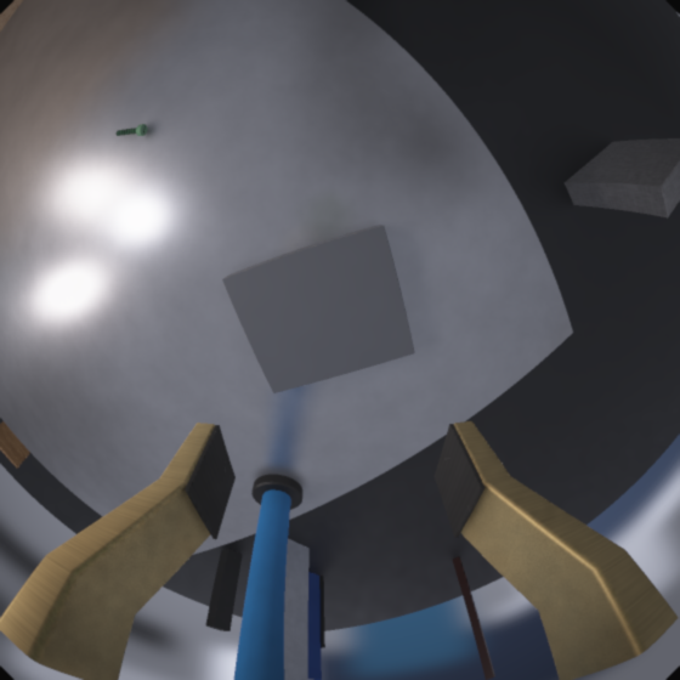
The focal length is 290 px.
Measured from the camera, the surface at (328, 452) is 42.9cm away.
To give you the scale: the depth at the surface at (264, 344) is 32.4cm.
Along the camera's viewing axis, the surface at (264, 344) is 32.4cm out.
